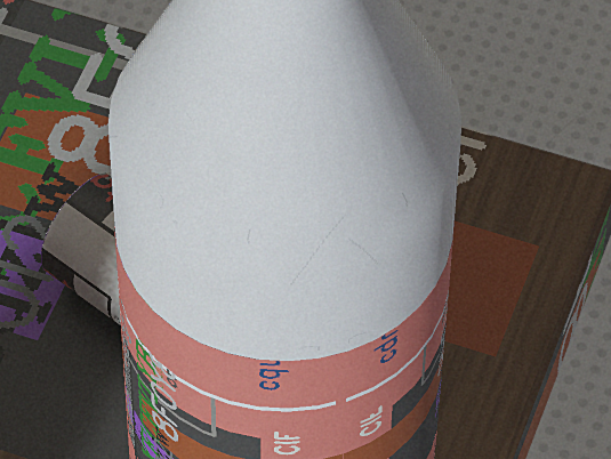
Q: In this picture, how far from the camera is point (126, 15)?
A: about 1720 mm
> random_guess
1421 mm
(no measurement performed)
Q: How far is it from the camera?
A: about 1720 mm
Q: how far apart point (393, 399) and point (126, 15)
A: about 1021 mm
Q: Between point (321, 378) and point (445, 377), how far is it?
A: about 173 mm
